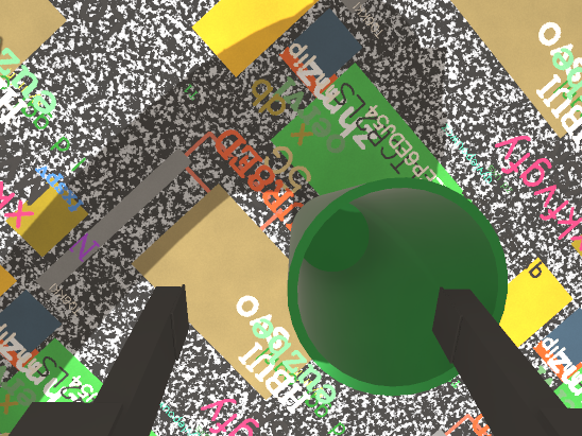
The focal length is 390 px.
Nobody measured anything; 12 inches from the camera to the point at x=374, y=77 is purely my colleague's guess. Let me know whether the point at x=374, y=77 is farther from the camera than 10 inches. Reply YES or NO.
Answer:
NO
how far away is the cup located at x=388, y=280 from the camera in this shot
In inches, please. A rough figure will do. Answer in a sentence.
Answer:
I'd say 7 inches.
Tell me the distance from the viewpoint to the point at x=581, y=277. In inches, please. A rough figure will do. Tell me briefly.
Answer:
9 inches, roughly.
